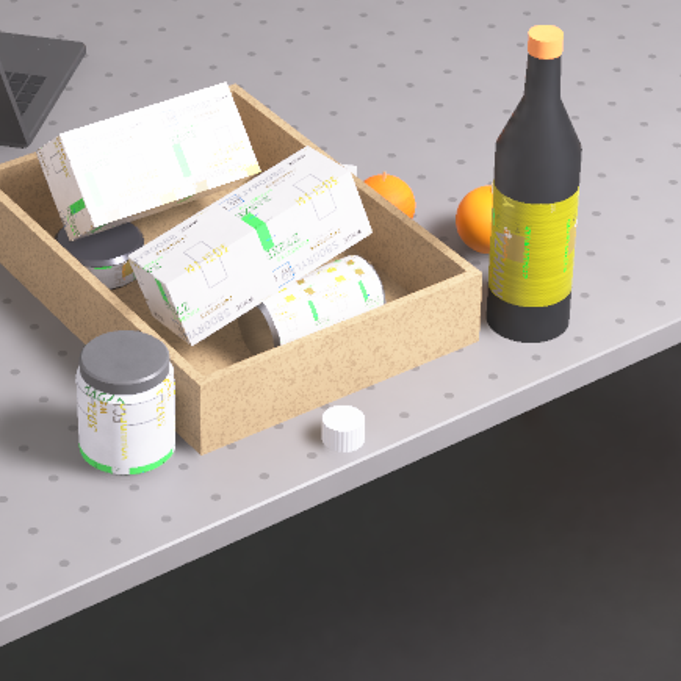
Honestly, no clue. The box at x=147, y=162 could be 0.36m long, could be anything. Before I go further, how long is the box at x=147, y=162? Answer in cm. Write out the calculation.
Depth ≈ 255.7 cm
Edge pixels: (52, 192), (242, 128)
Size in pixels = √((242 - 52)² + (192 - 128)²) = 200 px
Focal length ≈ 2730 px
Real size = depth · size in pixels / focal length = 255.7 · 200 / 2730 = 18.7 cm
